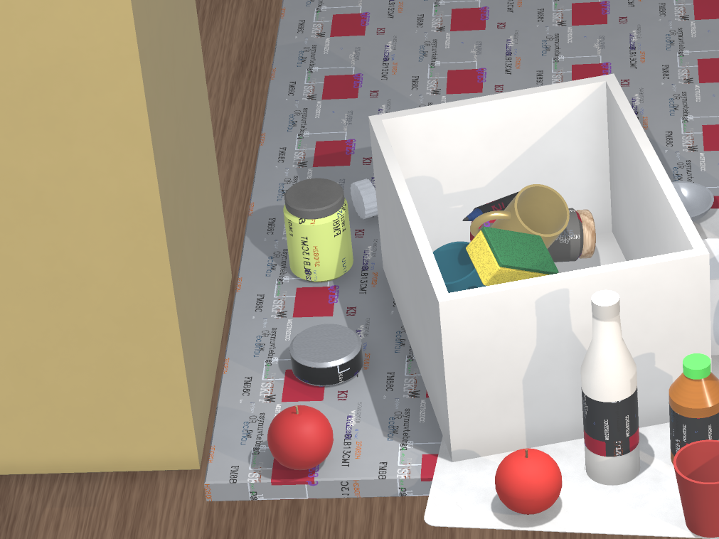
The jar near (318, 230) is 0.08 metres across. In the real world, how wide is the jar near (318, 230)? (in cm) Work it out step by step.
Real size ≈ 8.0 cm (from the question)
There's nothing to calculate: the width is 8.0 cm.
